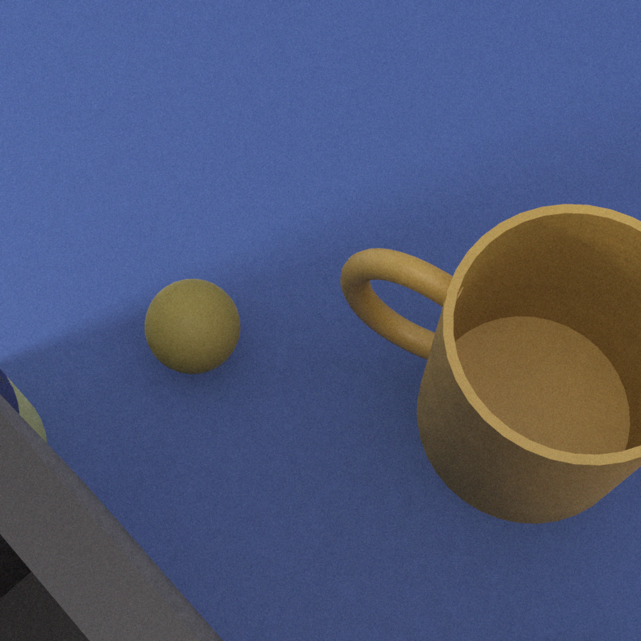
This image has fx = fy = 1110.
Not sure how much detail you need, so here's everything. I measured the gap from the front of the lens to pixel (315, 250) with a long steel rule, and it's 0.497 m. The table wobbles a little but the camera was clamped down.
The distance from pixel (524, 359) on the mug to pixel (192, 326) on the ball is 0.142 m.
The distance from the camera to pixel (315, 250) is 0.497 m.
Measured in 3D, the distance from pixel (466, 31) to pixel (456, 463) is 0.226 m.
